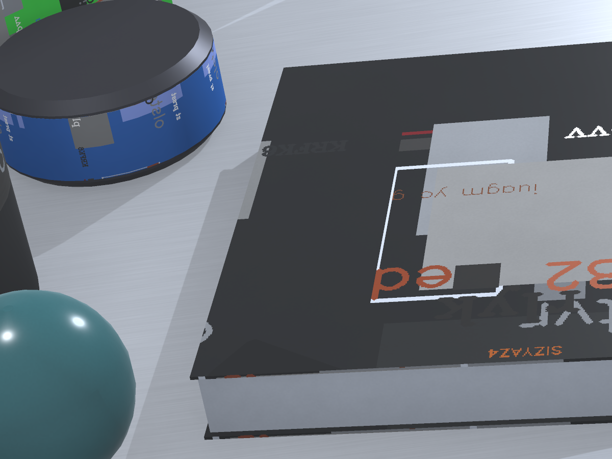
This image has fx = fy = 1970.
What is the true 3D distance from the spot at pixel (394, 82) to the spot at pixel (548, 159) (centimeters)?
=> 8cm
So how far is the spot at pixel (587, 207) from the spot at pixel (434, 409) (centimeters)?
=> 8.6cm
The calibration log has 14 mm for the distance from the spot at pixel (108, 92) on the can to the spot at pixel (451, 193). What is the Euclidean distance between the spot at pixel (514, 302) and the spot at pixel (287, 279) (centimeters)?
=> 7cm
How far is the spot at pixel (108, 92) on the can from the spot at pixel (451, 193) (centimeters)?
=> It looks closer to 13.6cm, so I'd double-check that 14 mm.
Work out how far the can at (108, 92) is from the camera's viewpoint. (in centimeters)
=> 67.5cm
